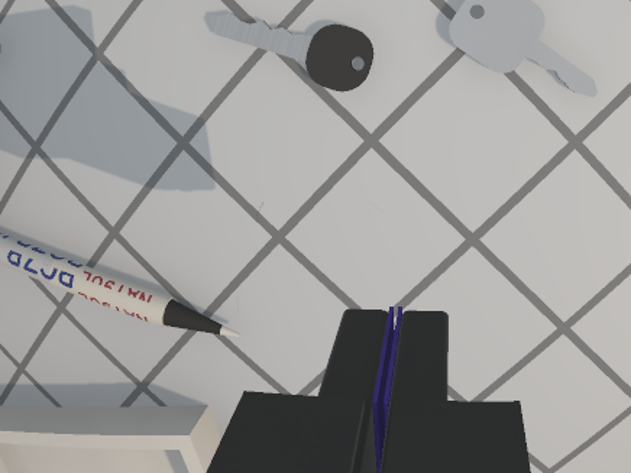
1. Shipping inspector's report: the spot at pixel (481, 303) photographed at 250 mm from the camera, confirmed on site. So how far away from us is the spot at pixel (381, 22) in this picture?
It's 225 mm away.
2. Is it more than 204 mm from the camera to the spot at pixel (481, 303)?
Yes.
